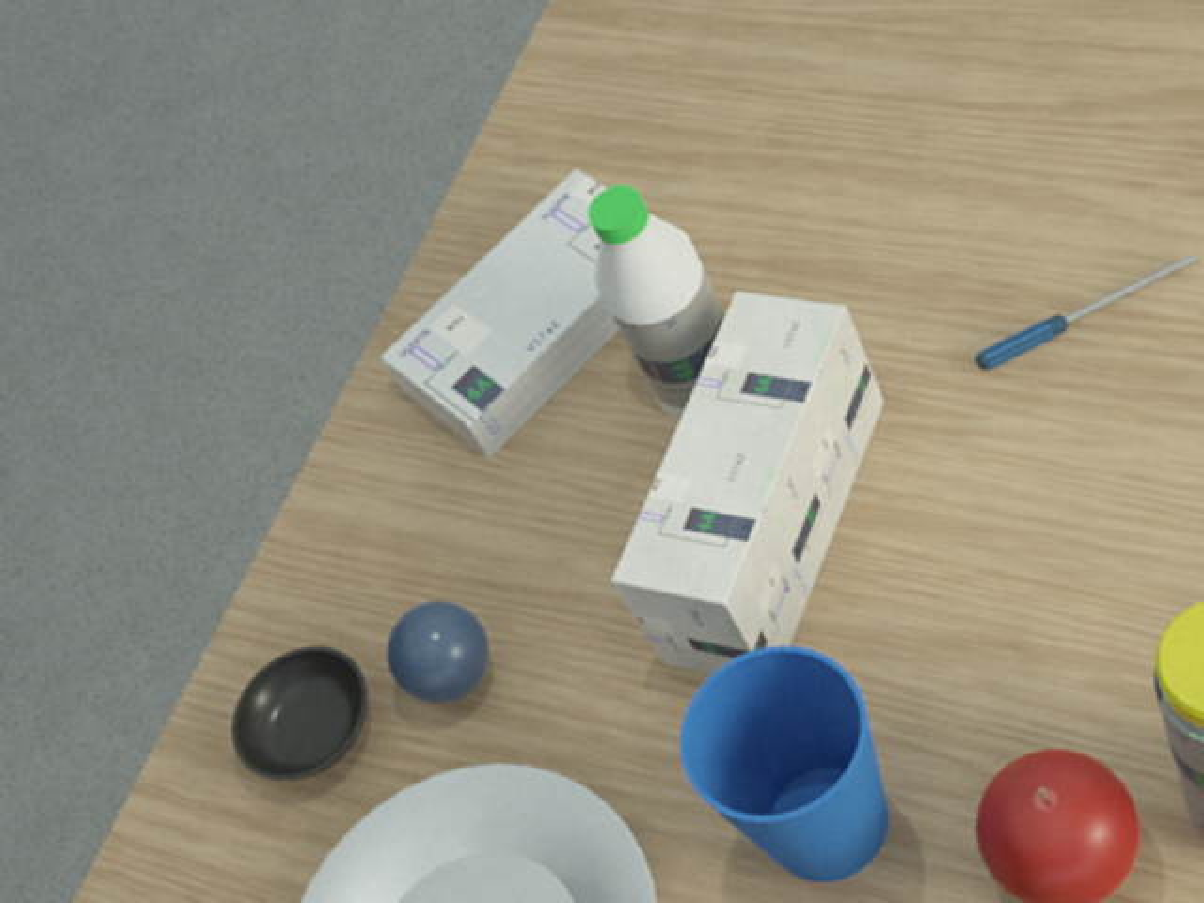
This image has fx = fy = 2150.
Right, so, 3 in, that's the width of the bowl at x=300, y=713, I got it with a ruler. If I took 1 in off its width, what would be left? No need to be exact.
2 in
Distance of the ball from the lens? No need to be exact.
42 in
